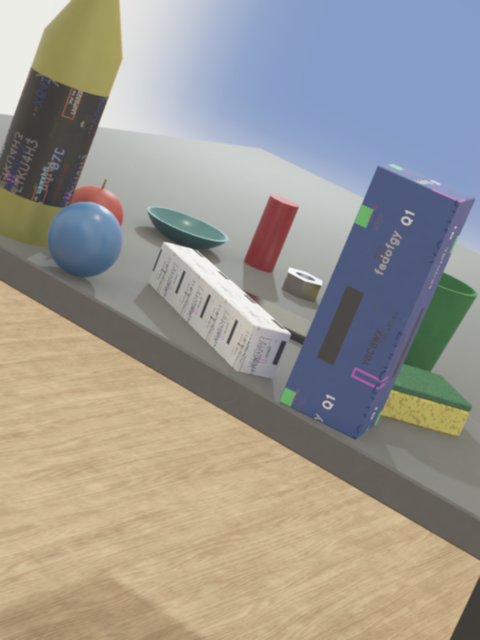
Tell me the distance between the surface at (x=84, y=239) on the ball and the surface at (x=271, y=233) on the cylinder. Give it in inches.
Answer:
15 in
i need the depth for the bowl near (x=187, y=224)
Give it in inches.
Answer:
64 in
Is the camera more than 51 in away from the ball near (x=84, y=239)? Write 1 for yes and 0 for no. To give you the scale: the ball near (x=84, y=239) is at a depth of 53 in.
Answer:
1
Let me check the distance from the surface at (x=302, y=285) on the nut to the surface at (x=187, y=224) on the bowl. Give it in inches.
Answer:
7 in
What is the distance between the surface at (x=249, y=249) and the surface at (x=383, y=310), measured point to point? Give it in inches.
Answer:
21 in
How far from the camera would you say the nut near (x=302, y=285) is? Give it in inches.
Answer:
65 in
